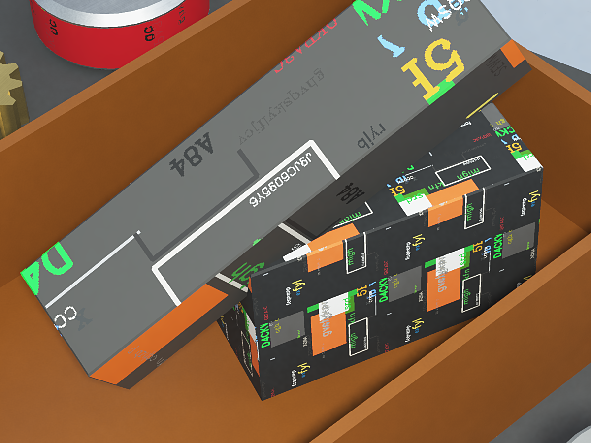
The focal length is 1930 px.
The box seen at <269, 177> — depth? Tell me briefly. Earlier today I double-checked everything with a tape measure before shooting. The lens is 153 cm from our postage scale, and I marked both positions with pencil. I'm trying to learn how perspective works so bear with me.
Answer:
Close to 68.9 cm.
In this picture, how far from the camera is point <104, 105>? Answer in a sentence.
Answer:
I'd say 79.1 cm.
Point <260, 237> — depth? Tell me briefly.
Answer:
Around 68.5 cm.
